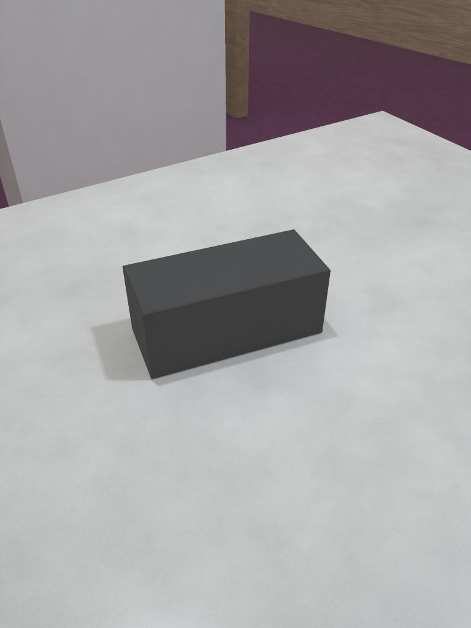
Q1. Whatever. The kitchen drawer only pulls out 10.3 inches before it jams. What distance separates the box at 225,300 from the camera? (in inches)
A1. Approx. 11.5 inches

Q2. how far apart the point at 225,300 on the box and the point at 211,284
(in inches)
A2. Approx. 0.5 inches

